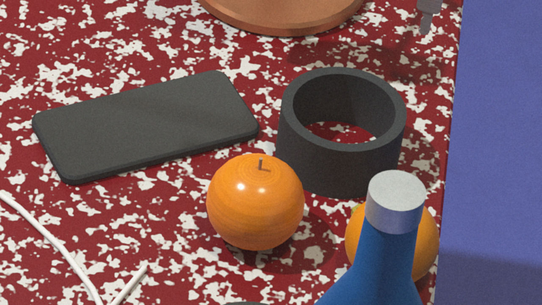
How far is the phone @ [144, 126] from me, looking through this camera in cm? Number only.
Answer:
145.9
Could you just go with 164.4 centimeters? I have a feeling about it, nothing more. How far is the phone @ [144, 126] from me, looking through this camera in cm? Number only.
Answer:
145.9
